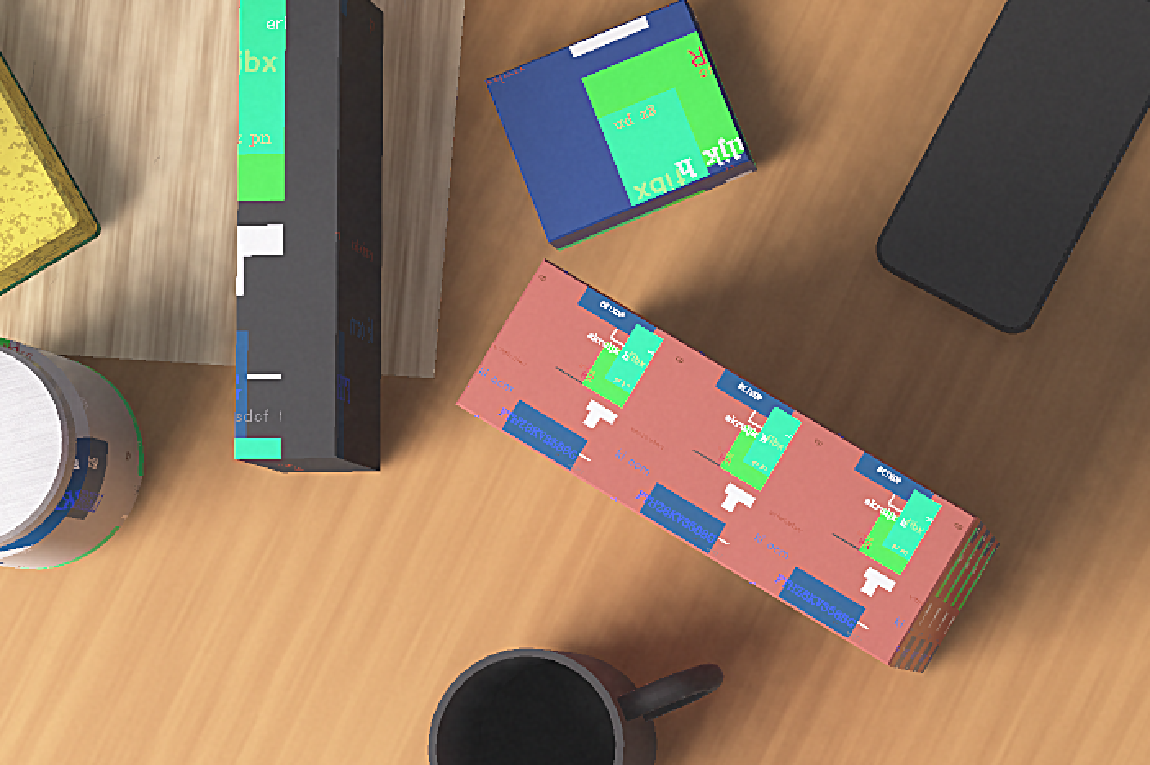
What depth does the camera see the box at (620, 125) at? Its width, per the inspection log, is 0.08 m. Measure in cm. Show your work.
Physical size = 8.0 cm (as stated)
Opposite edges: (519, 166), (722, 83)
Size in pixels = √((722 - 519)² + (166 - 83)²) = 219 px
Focal length ≈ 3970 px
Distance from the camera = focal length × physical size / size in pixels = 3970 × 8.0 / 219 = 145.0 cm
